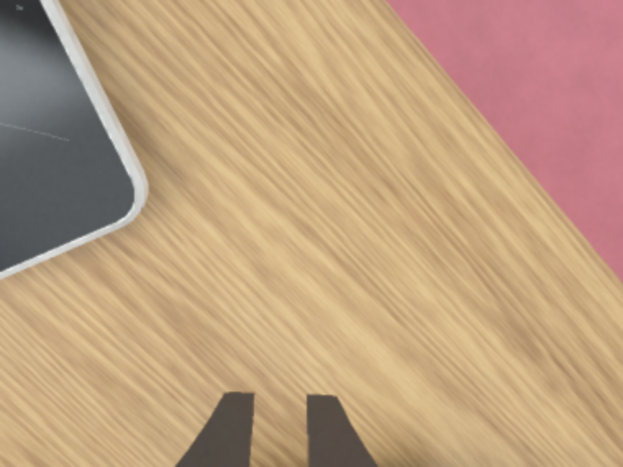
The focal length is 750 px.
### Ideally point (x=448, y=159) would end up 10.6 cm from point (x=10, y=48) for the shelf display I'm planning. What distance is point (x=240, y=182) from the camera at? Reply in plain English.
19.2 cm or so.

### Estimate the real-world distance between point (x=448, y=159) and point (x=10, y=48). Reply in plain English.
It's about 10.9 cm.

